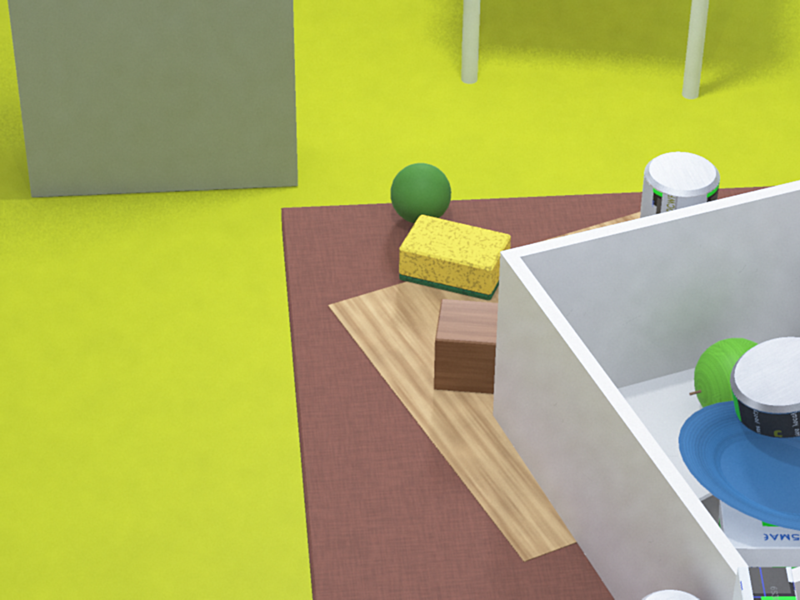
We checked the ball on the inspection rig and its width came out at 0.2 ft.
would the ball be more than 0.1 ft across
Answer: Yes
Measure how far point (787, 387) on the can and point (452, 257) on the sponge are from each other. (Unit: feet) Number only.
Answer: 1.4
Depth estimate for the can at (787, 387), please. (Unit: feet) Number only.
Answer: 5.9
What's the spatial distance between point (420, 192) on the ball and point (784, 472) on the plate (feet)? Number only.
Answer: 1.8
